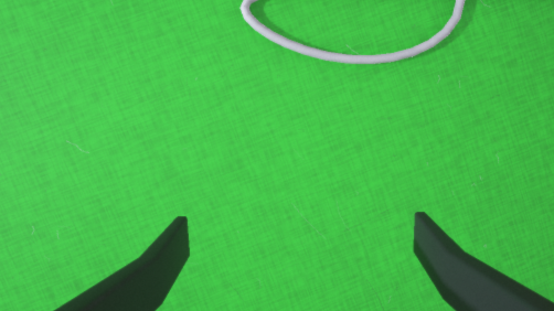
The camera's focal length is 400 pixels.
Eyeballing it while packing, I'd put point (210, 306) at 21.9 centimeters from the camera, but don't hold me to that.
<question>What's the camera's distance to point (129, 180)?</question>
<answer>27.7 centimeters</answer>
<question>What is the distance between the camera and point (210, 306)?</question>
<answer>28.8 centimeters</answer>
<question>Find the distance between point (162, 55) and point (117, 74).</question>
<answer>3.3 centimeters</answer>
